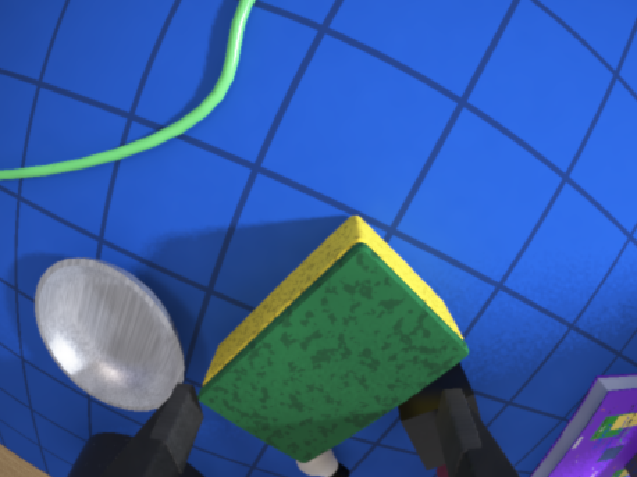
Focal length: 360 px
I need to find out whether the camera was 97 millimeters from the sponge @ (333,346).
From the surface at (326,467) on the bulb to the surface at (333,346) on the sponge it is 98 millimeters.
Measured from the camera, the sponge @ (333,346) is 114 millimeters away.
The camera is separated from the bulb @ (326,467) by 163 millimeters.
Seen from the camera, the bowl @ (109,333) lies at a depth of 156 millimeters.
